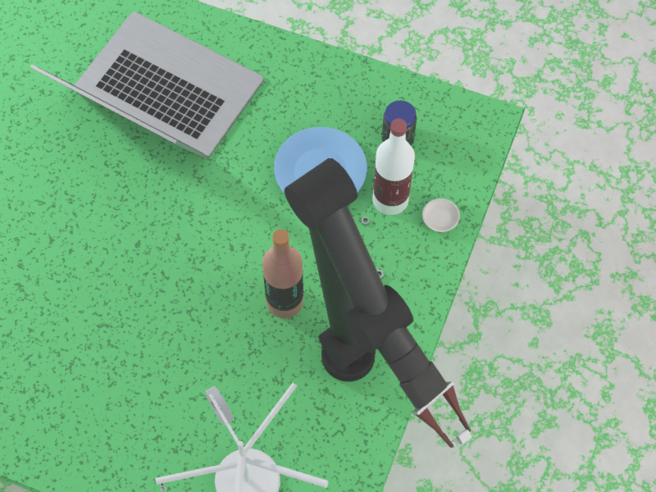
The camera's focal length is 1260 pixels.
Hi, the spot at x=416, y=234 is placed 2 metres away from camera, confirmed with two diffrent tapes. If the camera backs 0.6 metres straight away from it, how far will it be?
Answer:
That comes to 2.6 metres.
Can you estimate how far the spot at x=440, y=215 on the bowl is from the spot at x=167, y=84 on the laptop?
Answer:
0.51 metres
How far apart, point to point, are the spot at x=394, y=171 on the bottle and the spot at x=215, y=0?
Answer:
I get 1.11 metres.
